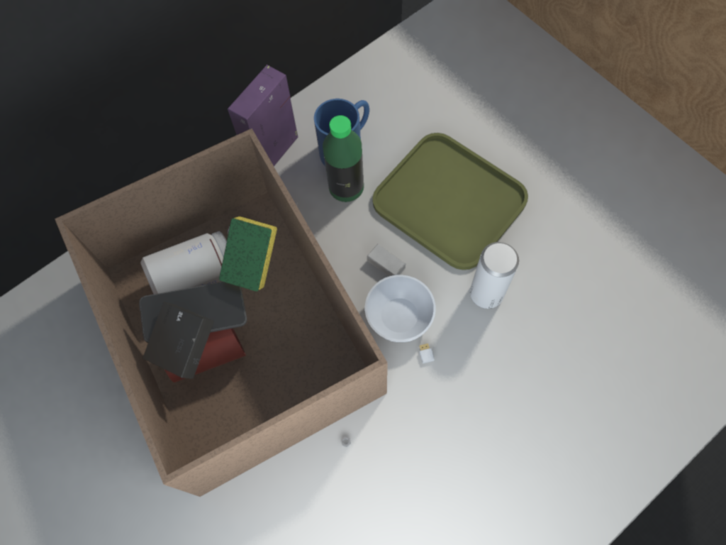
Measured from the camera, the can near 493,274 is 916 mm away.
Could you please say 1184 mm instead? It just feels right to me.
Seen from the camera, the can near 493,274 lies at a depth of 916 mm.
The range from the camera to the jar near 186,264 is 985 mm.
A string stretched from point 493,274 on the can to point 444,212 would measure 215 mm.
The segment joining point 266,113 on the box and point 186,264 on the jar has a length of 262 mm.
